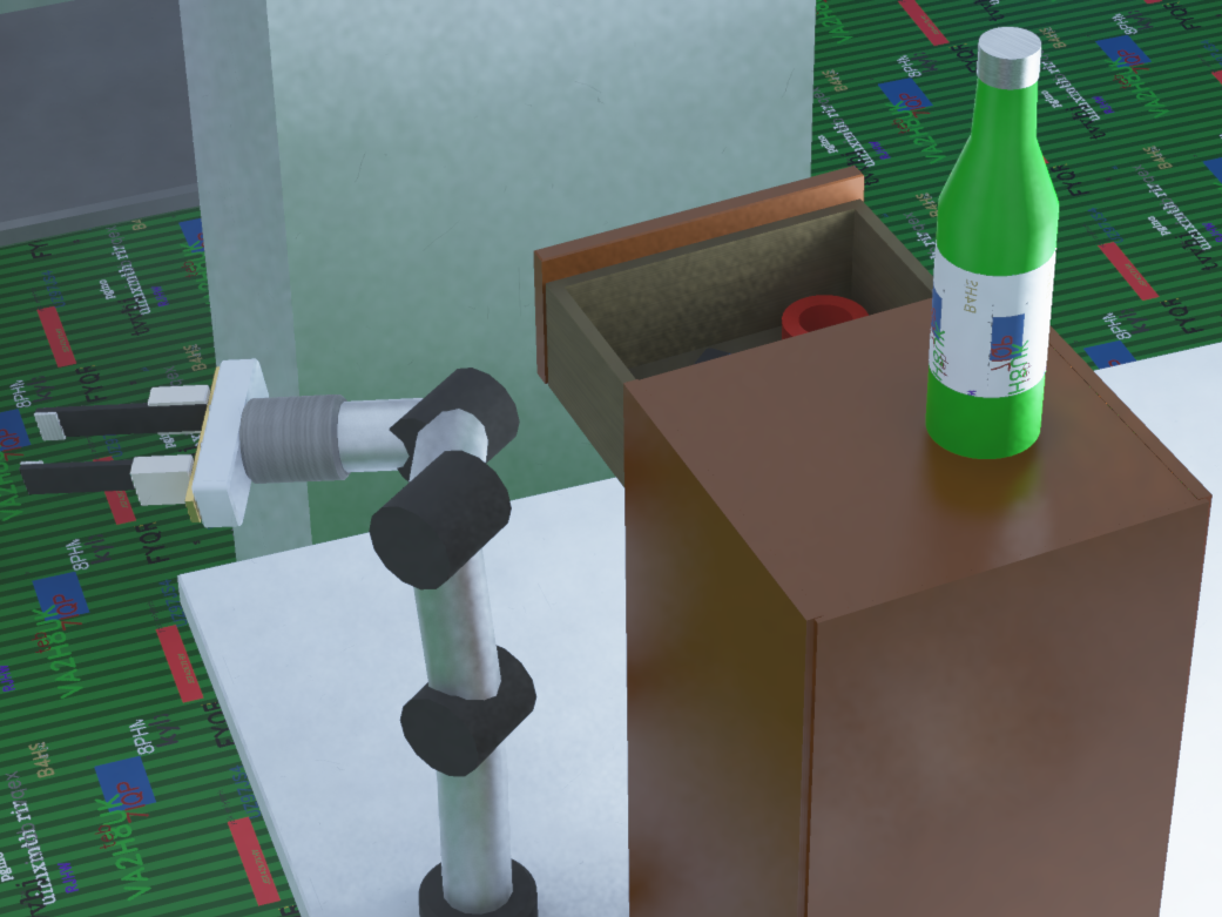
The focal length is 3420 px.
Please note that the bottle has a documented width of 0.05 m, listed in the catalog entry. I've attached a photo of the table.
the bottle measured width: 0.05 m
